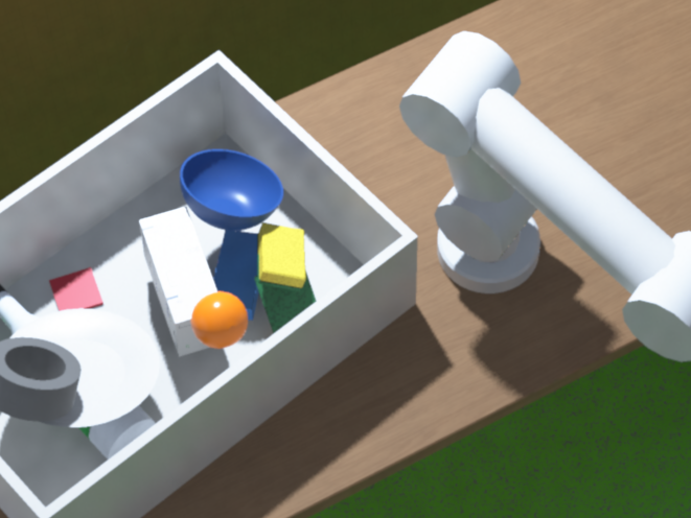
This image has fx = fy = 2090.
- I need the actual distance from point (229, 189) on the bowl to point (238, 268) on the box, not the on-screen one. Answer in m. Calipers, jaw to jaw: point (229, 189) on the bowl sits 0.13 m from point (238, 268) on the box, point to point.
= 0.13
